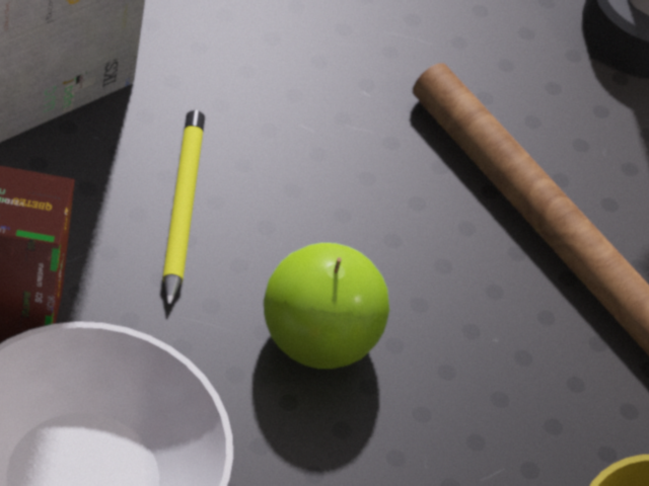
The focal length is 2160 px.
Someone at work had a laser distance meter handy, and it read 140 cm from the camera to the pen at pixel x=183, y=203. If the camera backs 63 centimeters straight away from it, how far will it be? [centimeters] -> 203
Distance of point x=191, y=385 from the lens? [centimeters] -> 128.6
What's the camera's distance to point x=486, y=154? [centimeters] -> 145.2
